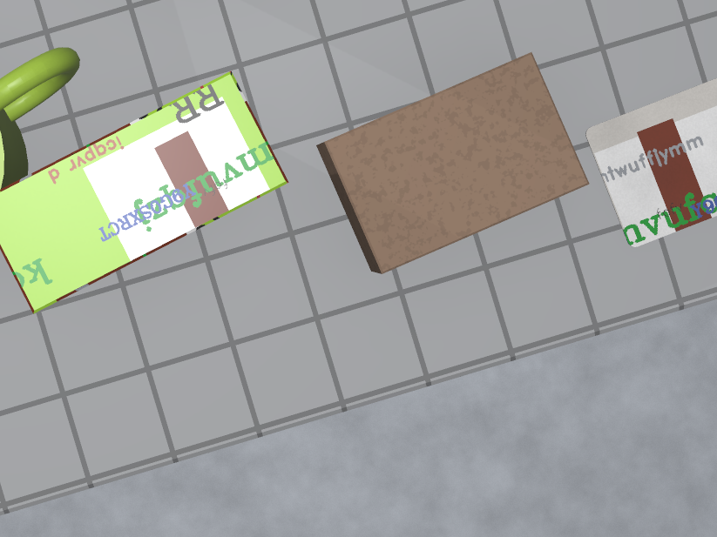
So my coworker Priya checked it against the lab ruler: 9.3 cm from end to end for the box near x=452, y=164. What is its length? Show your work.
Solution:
Actual span ~ 9.3 cm, as given
So the length is 9.3 cm.
